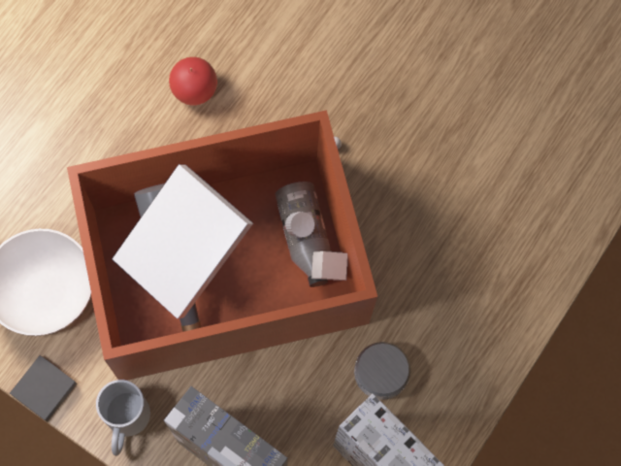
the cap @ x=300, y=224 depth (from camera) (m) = 1.8
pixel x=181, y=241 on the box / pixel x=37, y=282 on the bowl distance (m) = 0.3
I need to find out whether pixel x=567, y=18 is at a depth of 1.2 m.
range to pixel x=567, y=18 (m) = 2
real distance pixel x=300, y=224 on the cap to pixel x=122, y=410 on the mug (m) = 0.4
